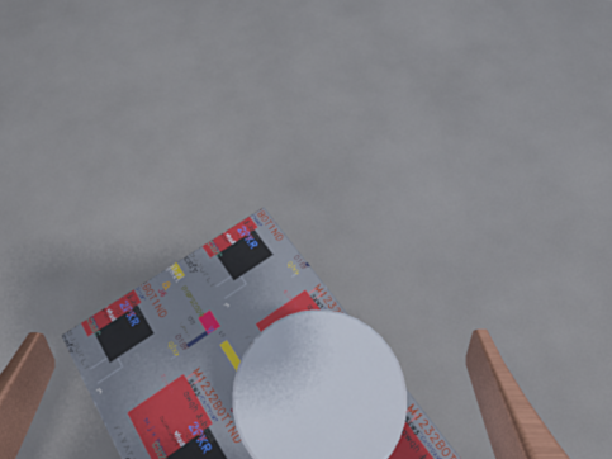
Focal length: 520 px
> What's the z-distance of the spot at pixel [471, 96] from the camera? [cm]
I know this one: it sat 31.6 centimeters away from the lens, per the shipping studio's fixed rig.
31.6 cm
